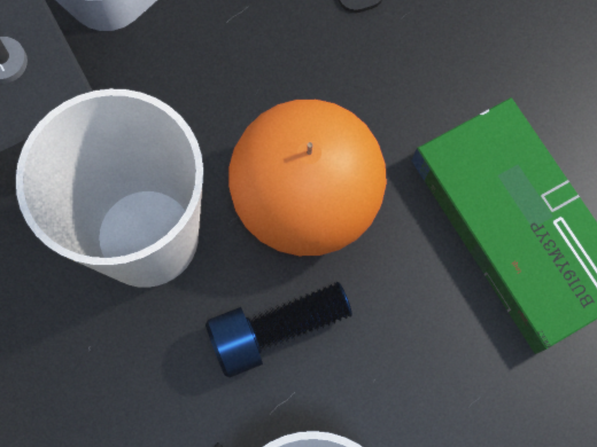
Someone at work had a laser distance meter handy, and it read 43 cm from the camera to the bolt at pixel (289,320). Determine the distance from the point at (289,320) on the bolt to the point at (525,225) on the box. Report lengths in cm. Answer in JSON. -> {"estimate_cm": 13.2}
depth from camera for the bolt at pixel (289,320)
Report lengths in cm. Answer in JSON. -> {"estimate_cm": 43}
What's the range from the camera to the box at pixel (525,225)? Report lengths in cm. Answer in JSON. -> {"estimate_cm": 44.5}
